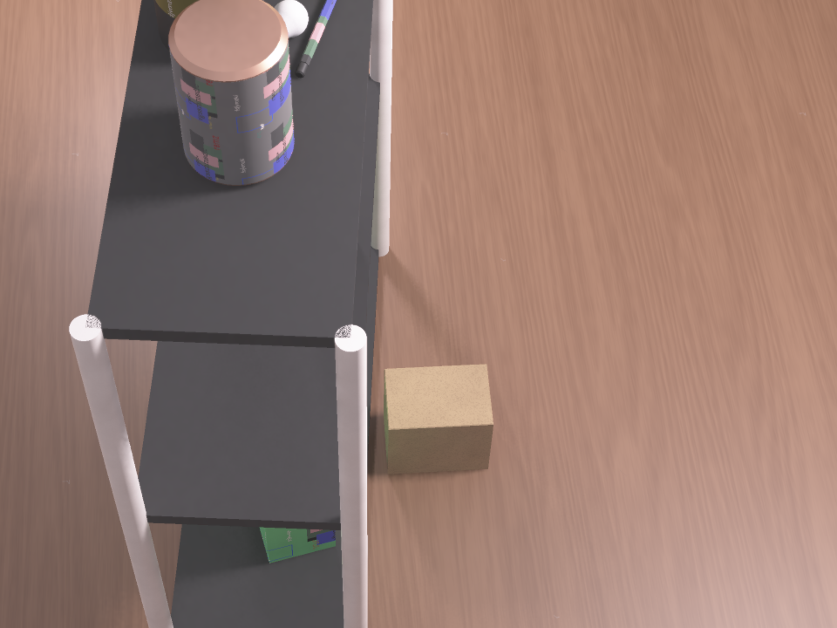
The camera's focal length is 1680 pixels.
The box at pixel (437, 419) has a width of 0.097 m.
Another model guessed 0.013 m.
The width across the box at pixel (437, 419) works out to 0.097 m.
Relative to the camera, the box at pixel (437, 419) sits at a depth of 1.52 m.
